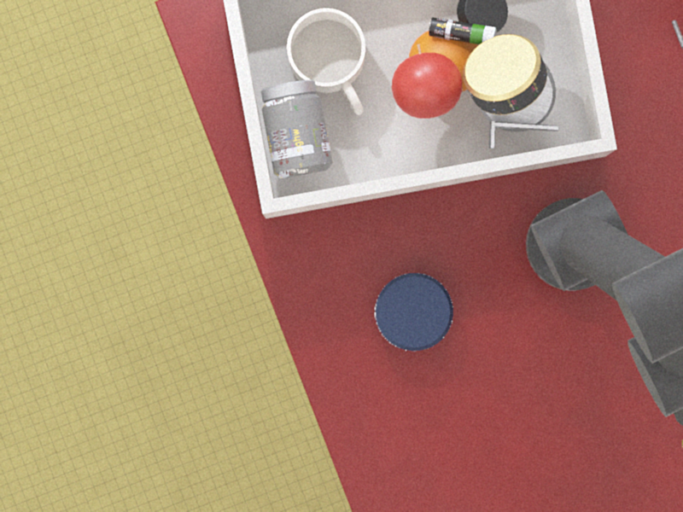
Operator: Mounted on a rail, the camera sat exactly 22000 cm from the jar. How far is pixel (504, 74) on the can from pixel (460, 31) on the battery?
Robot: 8 cm
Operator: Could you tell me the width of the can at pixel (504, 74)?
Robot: 8 cm
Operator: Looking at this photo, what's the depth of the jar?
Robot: Roughly 286 cm. The 22000 cm figure must have the wrong number or unit.
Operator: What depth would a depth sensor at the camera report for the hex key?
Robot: 291 cm
